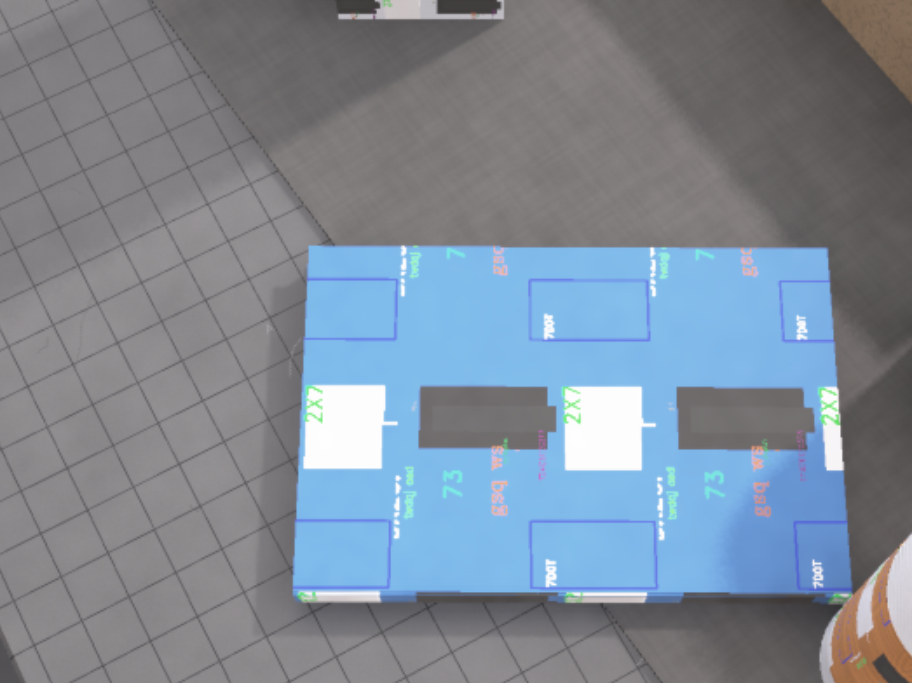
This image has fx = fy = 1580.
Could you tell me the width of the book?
About 141 mm.

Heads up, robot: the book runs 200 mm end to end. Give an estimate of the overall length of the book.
200 mm.

